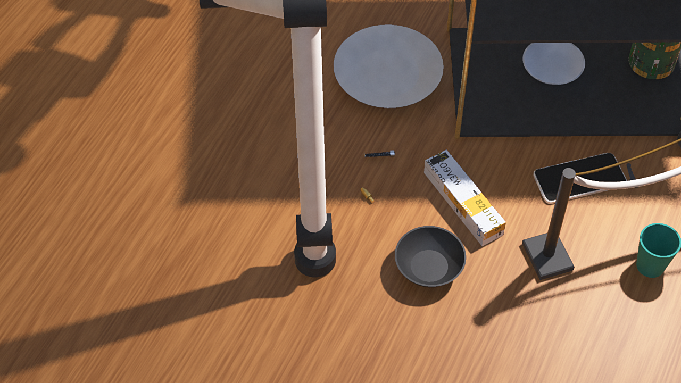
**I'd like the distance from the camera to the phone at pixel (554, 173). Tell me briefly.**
Depth: 6.9 feet.

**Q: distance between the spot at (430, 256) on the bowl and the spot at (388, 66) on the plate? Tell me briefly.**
Straight line: 1.4 feet.

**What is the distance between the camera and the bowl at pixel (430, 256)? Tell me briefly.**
About 6.6 feet.

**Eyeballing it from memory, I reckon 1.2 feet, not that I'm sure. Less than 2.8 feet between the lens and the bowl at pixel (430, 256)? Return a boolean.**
false

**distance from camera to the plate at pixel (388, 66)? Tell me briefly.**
Estimated at 7.4 feet.

